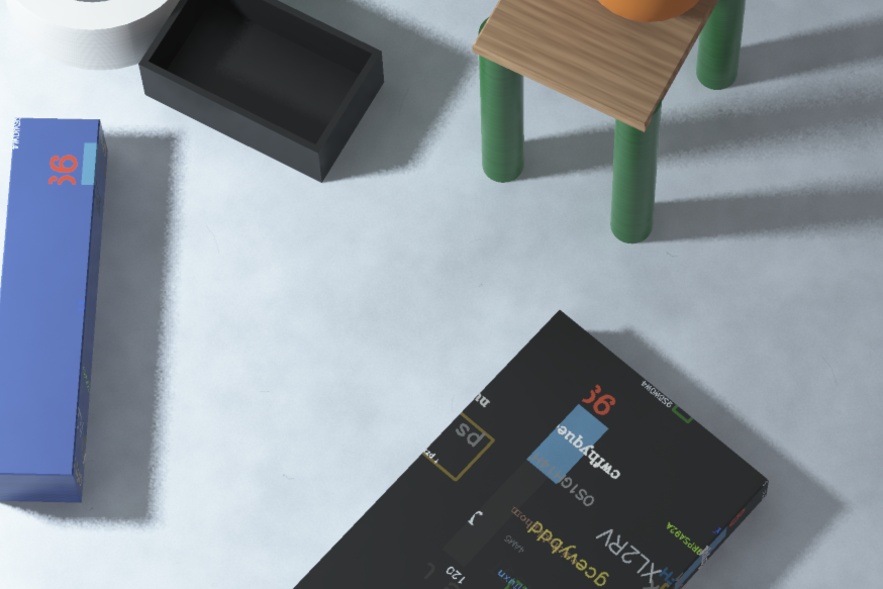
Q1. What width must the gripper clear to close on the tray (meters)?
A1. about 0.08 meters

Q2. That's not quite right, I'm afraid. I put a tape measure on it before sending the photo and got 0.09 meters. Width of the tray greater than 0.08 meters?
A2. yes

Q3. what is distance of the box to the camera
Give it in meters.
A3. about 2.29 meters

